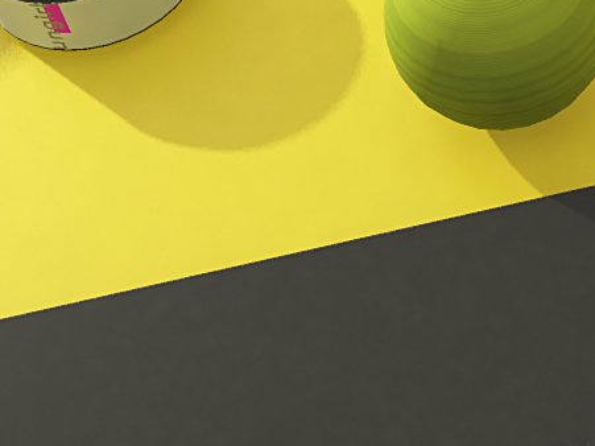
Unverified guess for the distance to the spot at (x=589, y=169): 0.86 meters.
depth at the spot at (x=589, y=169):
0.71 meters
